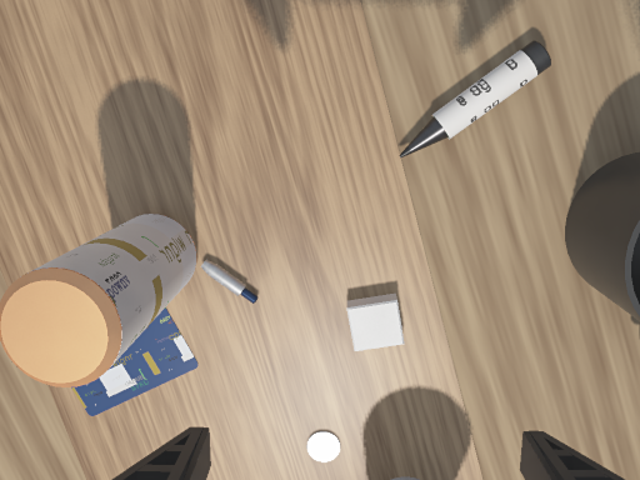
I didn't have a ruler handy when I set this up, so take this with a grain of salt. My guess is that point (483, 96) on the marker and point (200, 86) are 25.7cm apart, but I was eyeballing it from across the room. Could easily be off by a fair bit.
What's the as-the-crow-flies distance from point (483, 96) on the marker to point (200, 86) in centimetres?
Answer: roughly 16.3 centimetres
